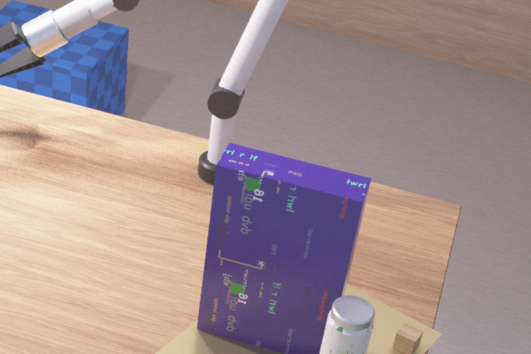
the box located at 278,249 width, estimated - 0.19 m.
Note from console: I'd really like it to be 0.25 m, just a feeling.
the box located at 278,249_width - 0.19 m.
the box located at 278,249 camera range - 1.34 m.
